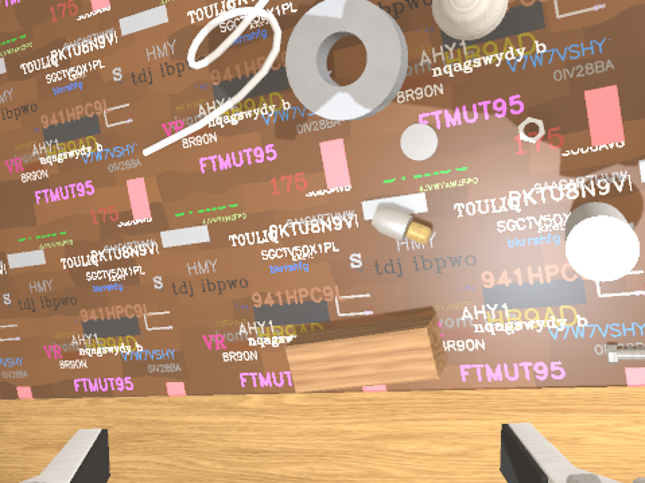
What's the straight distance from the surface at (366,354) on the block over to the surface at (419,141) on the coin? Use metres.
0.132 m.
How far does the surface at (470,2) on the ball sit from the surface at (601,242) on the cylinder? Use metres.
0.136 m.
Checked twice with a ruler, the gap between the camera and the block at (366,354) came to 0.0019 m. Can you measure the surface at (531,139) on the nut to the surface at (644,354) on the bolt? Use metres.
0.132 m.
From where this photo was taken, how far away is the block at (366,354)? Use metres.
Roughly 0.383 m. The 0.0019 m figure must have the wrong number or unit.
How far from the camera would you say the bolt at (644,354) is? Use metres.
0.354 m.
